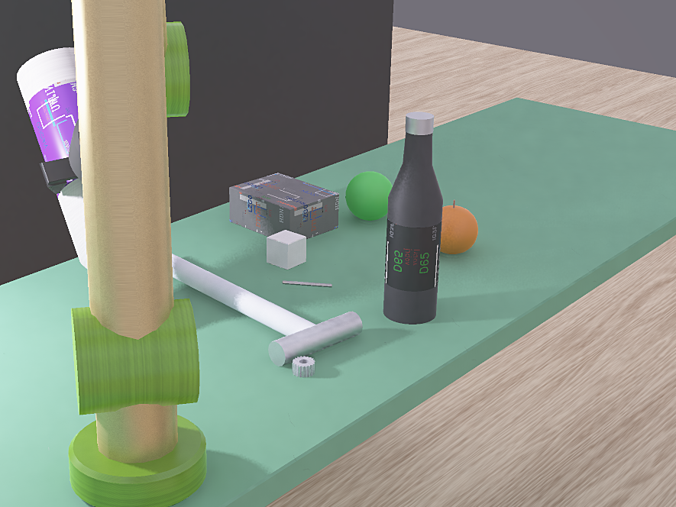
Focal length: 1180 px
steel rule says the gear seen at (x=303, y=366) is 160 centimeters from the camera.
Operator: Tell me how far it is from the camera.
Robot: 160 centimeters
